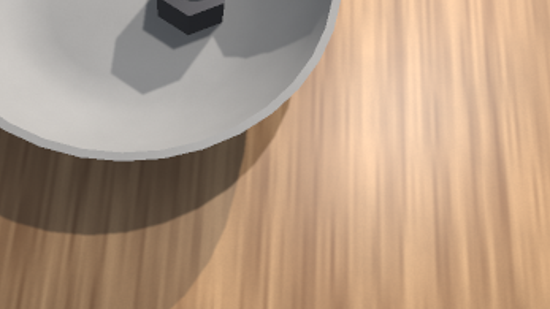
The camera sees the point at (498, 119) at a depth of 28.1 centimetres.
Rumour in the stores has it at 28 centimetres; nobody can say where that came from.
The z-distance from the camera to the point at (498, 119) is 28.1 centimetres.
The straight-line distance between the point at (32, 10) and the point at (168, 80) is 6.1 centimetres.
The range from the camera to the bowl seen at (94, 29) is 26.8 centimetres.
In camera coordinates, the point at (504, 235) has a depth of 26.3 centimetres.
